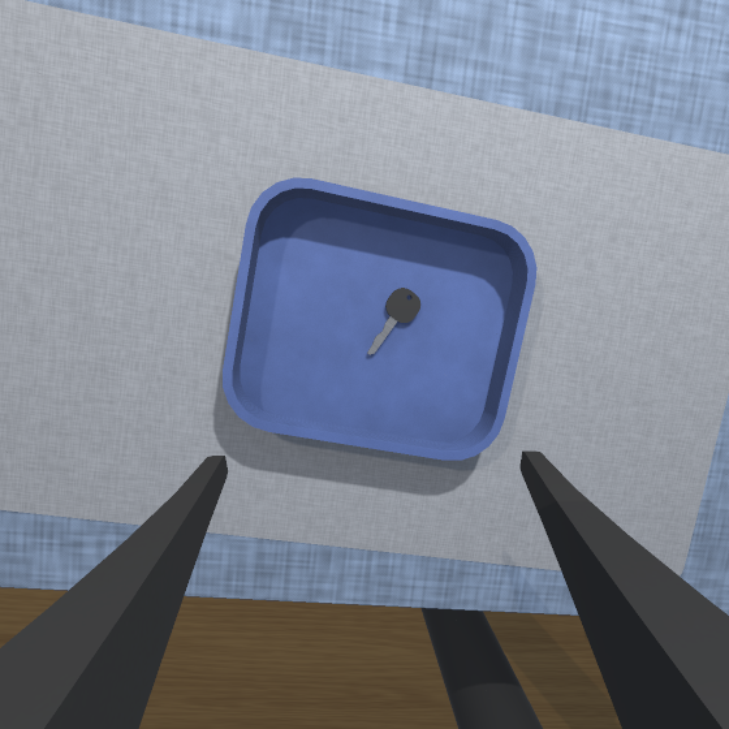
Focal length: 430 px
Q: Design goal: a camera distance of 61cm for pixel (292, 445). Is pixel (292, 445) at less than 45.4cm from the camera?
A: Yep.
